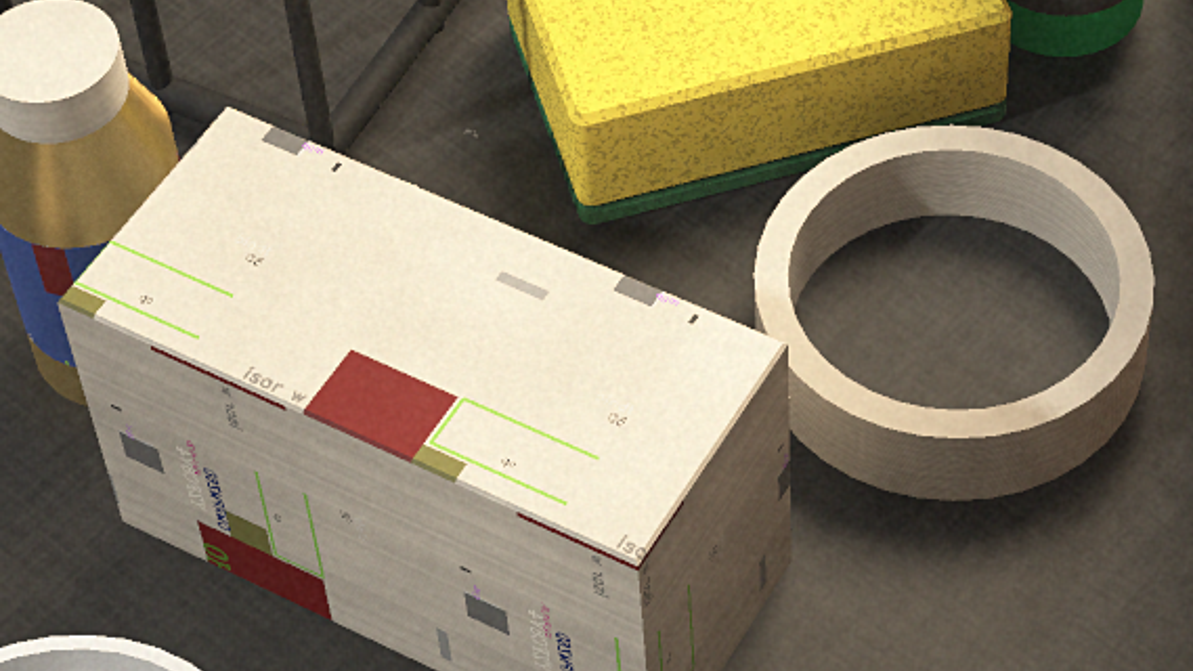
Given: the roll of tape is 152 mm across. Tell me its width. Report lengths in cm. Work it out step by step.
Real size = 15.2 cm (your figure)
So the width is 15.2 cm.
